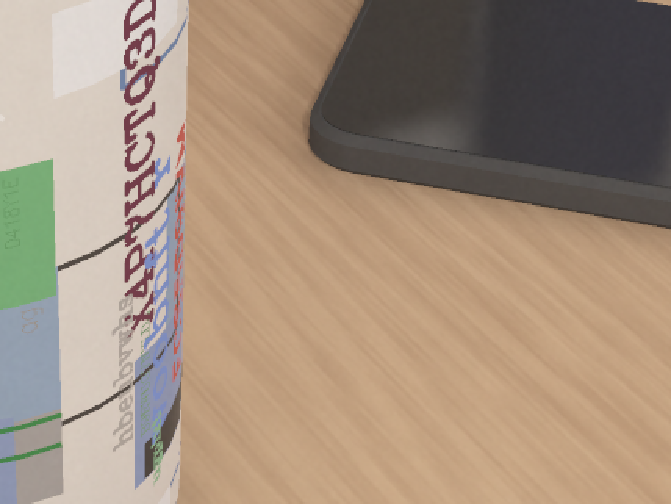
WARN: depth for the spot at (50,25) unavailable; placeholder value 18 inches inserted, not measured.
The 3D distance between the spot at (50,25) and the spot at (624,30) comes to 8 inches.
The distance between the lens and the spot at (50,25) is 9 inches.
